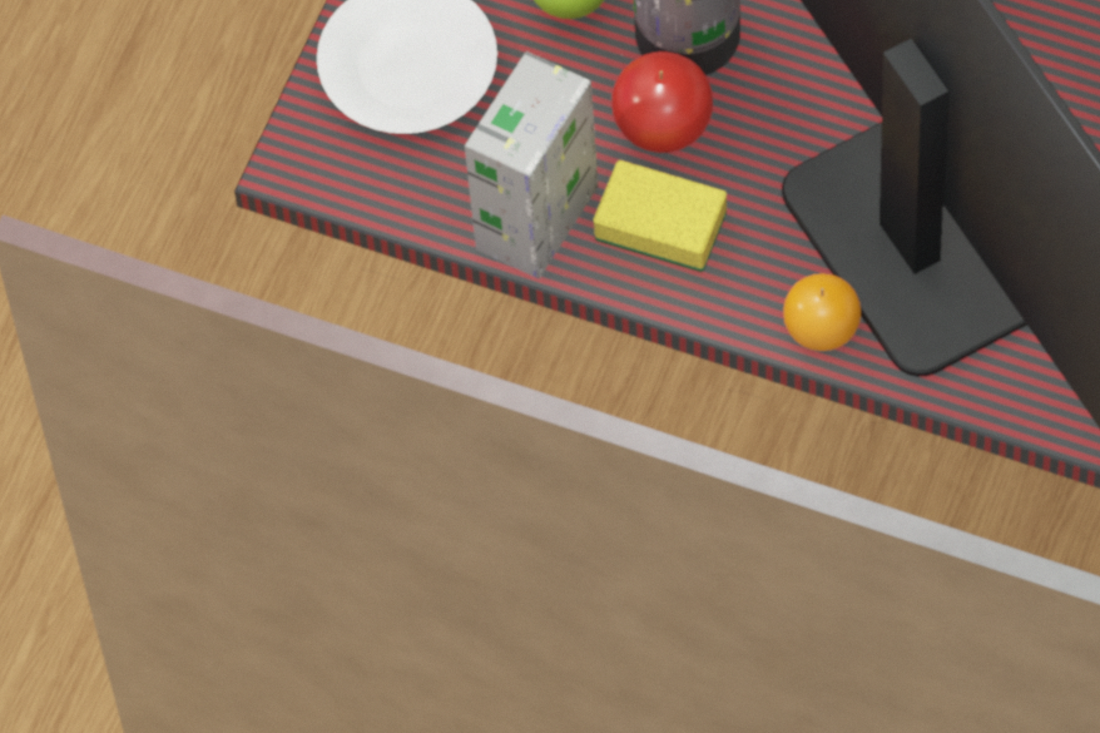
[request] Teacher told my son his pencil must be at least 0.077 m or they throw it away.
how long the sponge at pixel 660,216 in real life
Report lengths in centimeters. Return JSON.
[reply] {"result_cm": 10}
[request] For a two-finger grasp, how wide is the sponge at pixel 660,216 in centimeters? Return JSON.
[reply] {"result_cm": 7}
